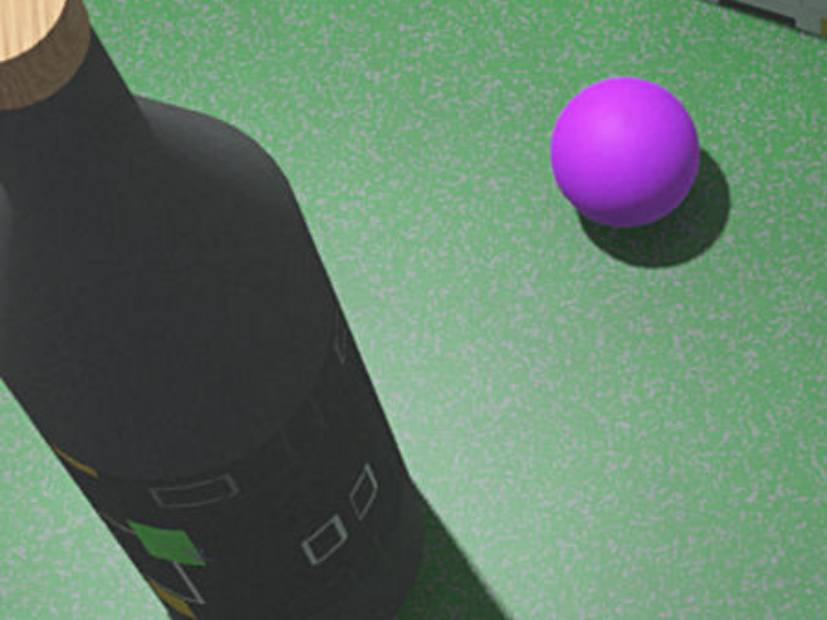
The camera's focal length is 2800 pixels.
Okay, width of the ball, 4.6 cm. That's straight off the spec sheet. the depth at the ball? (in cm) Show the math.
Real size ≈ 4.6 cm (as stated)
Endpoints: (560, 119), (690, 184)
Size in pixels = sqrt((690 - 560)^2 + (184 - 119)^2) = 145 px
Depth = focal length * real size / size in pixels = 2800 * 4.6 / 145 = 88.8 cm
